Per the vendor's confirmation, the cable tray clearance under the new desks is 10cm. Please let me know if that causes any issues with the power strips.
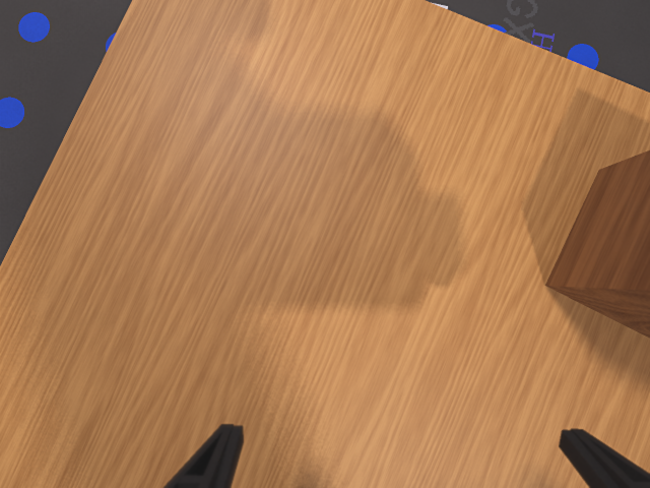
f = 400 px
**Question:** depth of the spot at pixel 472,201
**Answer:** 16.8cm

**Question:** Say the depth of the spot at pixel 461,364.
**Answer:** 16.2cm

